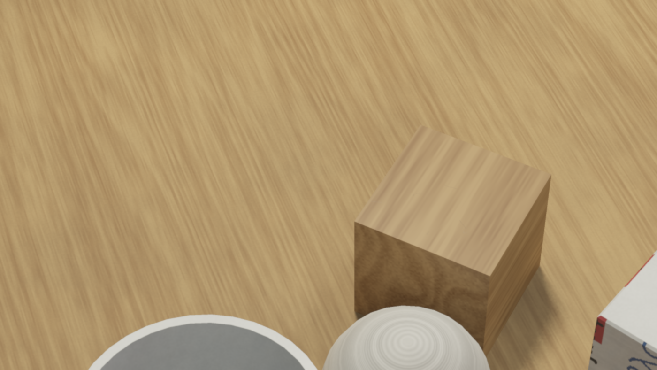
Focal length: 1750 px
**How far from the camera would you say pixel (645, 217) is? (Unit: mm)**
It's 651 mm away.

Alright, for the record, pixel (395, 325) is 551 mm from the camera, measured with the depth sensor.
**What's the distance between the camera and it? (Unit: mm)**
The stated value is 551 mm.

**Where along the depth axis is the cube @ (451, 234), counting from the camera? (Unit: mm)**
The depth is 583 mm.

